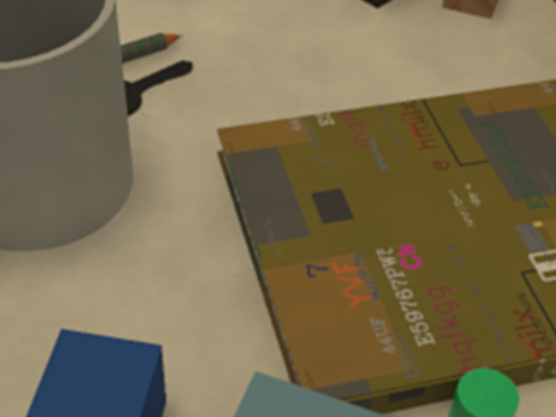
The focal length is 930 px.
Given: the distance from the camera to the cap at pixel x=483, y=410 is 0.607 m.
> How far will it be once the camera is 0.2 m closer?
0.407 m
